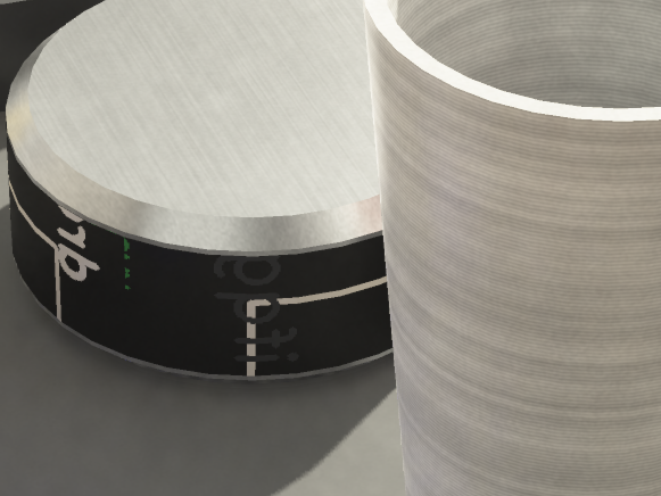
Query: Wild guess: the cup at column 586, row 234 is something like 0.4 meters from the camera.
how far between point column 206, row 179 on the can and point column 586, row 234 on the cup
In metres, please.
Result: 0.118 meters
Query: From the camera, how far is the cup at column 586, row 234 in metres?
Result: 0.48 meters
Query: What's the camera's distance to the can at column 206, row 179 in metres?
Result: 0.583 meters
